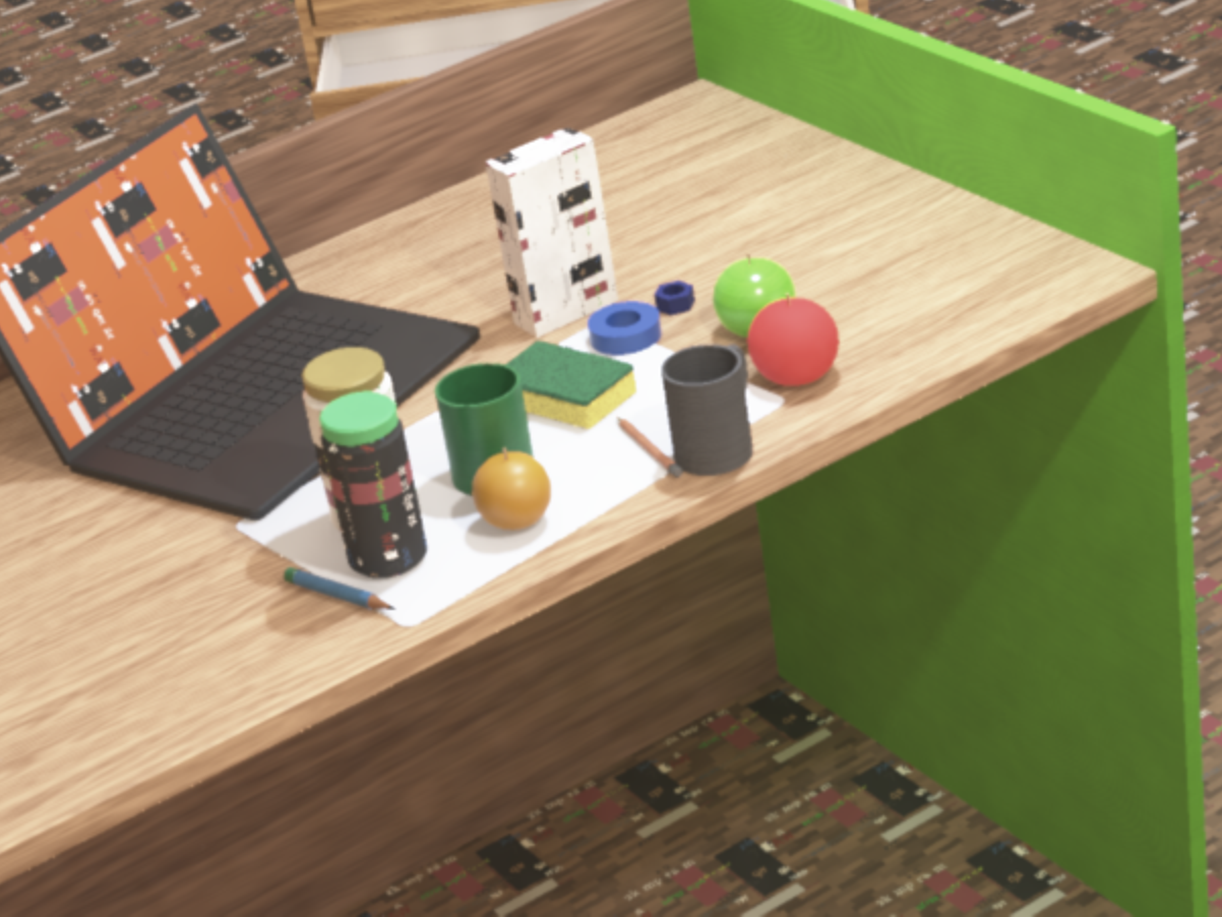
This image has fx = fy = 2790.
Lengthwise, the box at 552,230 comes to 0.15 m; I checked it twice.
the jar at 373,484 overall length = 0.13 m.
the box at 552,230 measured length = 0.15 m.
